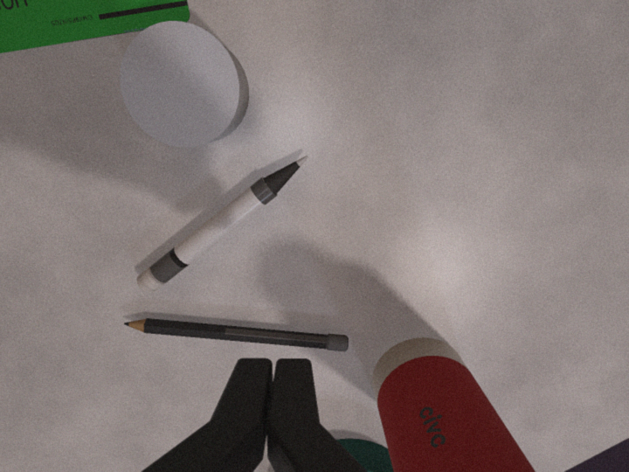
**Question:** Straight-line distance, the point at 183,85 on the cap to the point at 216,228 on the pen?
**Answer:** Estimated: 5.6 cm.

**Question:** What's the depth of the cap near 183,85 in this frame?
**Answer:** 12.9 cm from the camera.

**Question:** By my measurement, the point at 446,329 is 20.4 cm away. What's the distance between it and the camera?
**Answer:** The answer is 20.4 cm.

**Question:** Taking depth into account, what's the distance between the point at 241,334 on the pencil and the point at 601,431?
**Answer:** It comes to 21.6 cm.

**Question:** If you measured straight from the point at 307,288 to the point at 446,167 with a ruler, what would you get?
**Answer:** 8.8 cm

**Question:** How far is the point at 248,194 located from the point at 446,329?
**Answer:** It comes to 12.4 cm.

